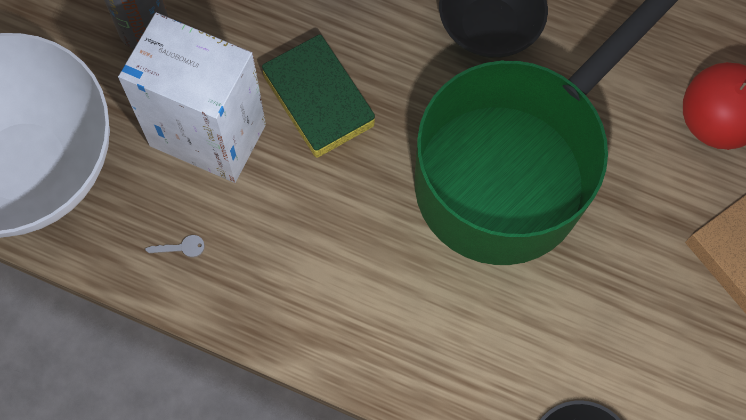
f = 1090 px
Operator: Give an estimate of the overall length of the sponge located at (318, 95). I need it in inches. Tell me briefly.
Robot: close to 4.3 in
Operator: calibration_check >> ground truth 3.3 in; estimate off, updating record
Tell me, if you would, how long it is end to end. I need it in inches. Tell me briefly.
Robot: It's 3.3 in long.
